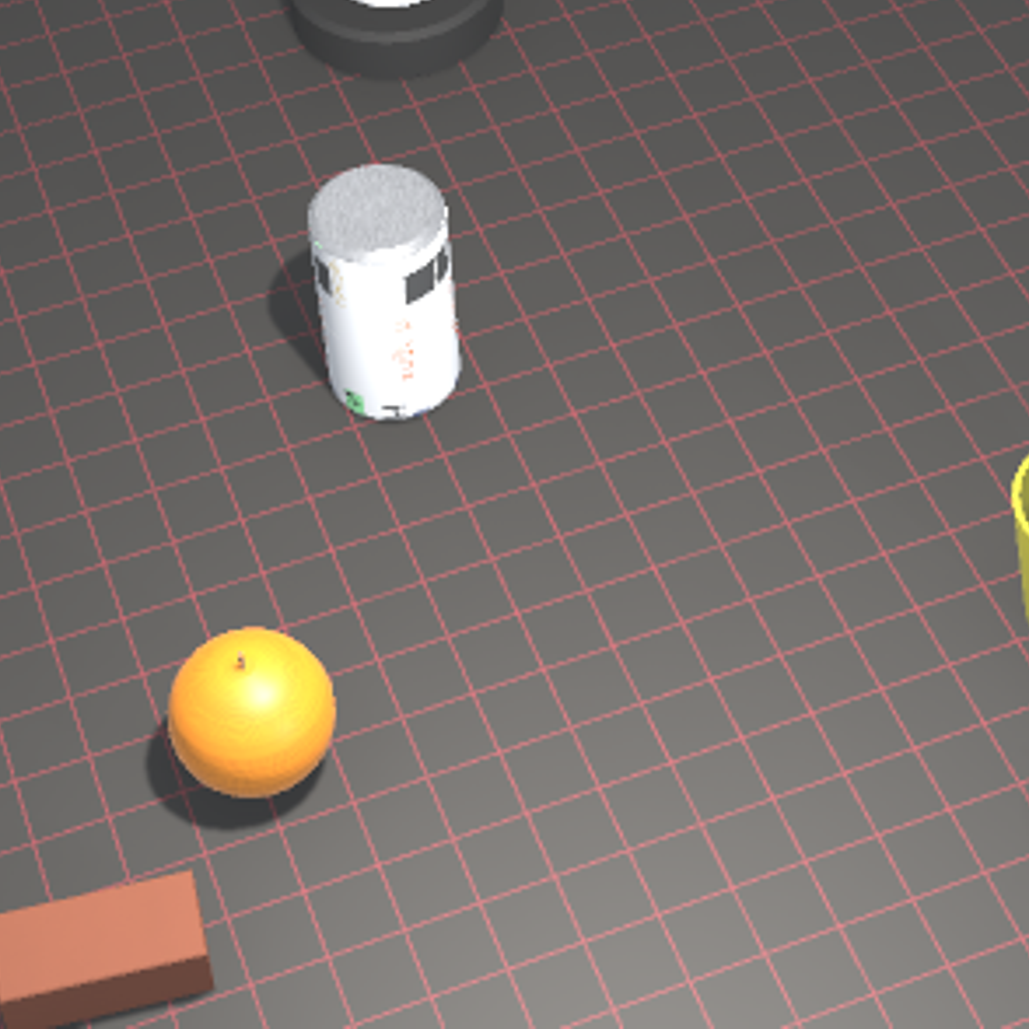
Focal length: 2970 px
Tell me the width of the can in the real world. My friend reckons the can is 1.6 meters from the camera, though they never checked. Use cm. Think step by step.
Distance ~ 142.9 cm
Endpoints: (319, 298), (448, 286)
Apparent span = sqrt((448 - 319)**2 + (298 - 286)**2) = 130 px
Actual span = distance * apparent span / focal length = 142.9 * 130 / 2970 = 6.3 cm
